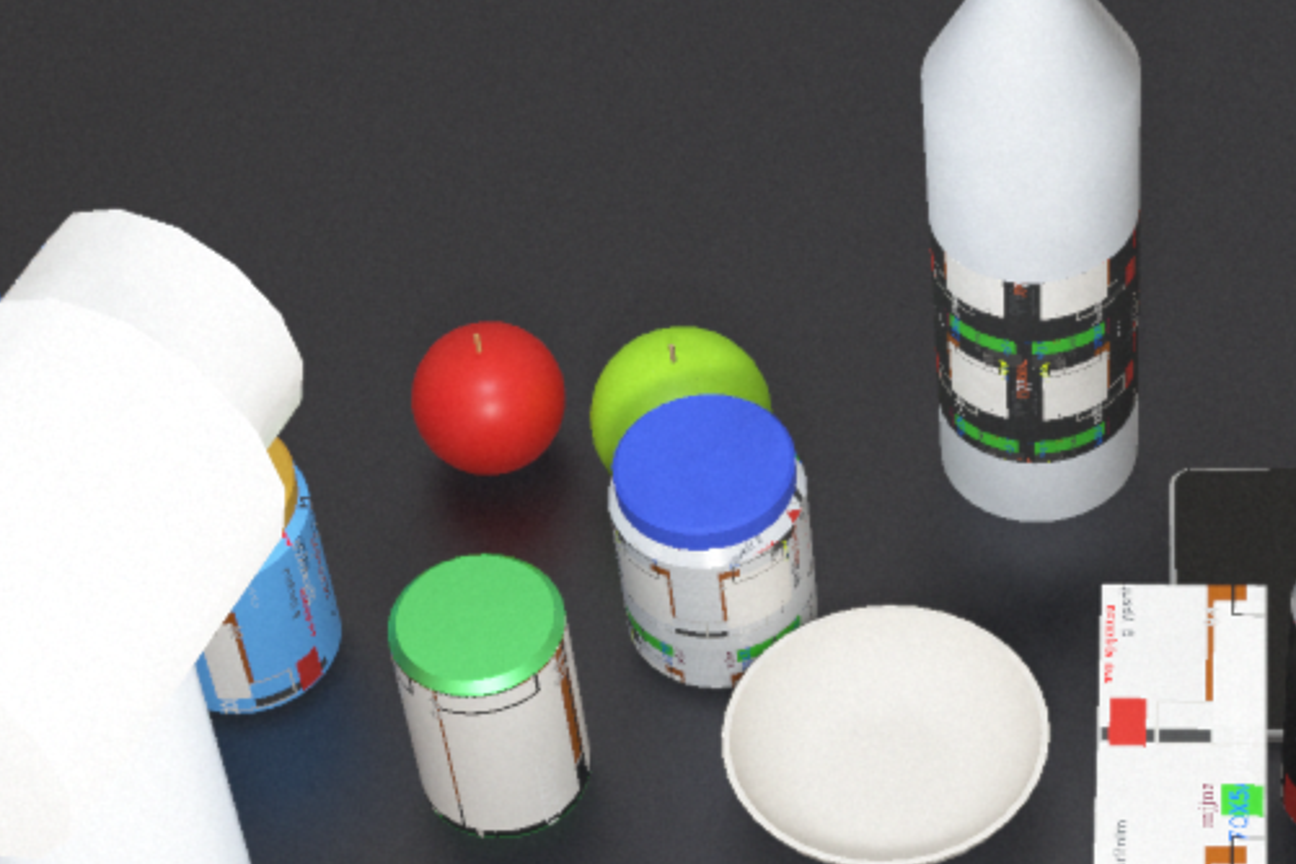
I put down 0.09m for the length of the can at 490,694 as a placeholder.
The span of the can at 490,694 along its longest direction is 0.12m.
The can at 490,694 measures 0.07m across.
